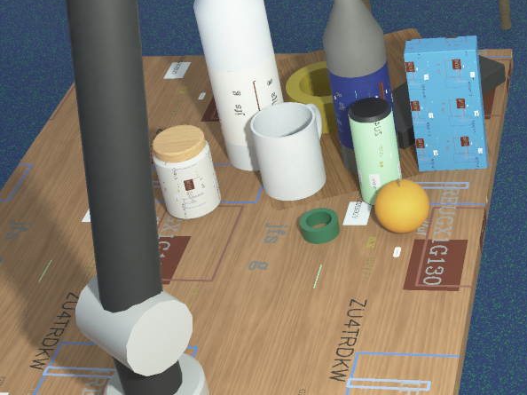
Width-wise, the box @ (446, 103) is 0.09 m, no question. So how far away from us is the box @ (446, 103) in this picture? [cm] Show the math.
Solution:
Actual span = 9.0 cm (your figure)
Edge pixels: (410, 107), (482, 100)
Span in pixels = sqrt((482 - 410)**2 + (107 - 100)**2) = 72 px
Focal length ~ 1290 px
Depth = focal length * actual span / span in pixels = 1290 * 9.0 / 72 = 161.2 cm
